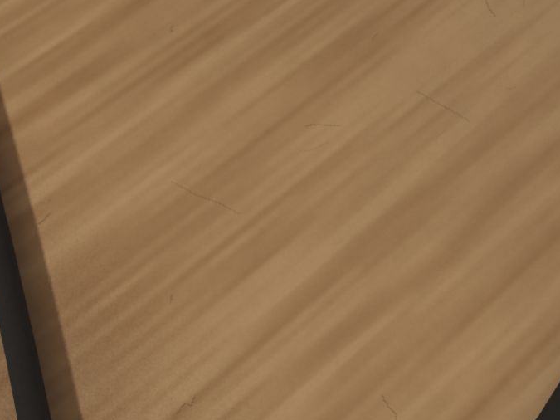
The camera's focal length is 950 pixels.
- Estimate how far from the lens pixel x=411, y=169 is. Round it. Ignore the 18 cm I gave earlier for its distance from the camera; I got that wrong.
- 22 cm
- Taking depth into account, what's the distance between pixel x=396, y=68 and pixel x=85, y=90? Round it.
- 8 cm
